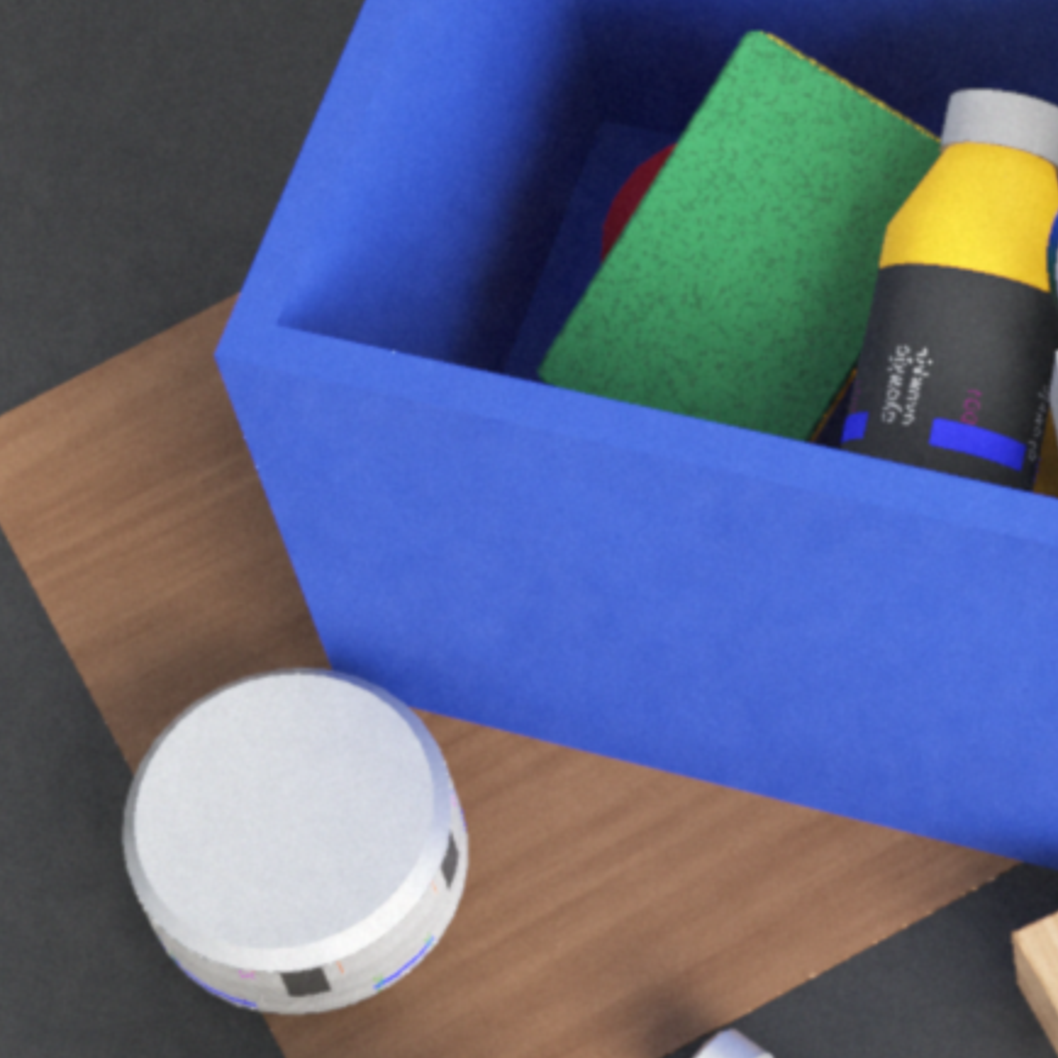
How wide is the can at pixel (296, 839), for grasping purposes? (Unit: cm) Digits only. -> 8
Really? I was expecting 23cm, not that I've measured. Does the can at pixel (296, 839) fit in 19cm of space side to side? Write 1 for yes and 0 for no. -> 1
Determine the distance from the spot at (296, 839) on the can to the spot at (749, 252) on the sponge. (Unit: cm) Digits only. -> 19
